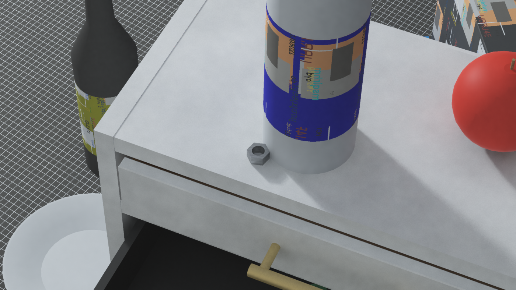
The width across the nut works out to 18 millimetres.
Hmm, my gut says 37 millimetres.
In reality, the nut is 18 millimetres wide.
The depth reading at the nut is 990 millimetres.
